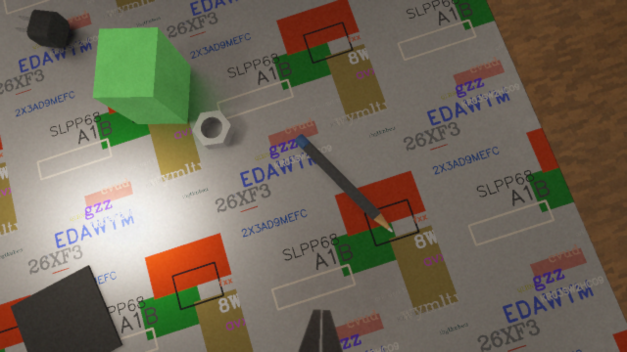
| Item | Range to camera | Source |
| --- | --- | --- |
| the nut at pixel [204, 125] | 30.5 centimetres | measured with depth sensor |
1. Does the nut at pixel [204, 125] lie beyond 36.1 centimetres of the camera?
no
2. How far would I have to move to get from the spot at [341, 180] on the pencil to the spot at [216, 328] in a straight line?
I get 13.7 centimetres.
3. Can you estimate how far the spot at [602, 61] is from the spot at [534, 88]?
15.6 centimetres
